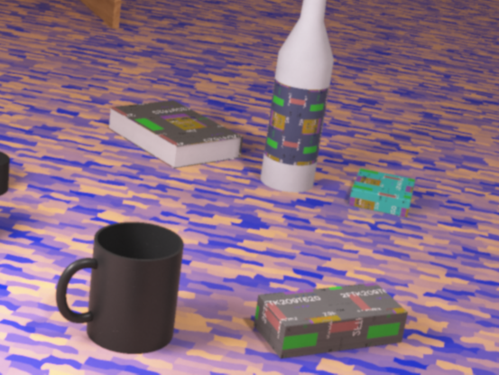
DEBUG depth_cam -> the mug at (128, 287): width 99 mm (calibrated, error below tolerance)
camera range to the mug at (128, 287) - 802 mm
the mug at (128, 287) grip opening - 99 mm
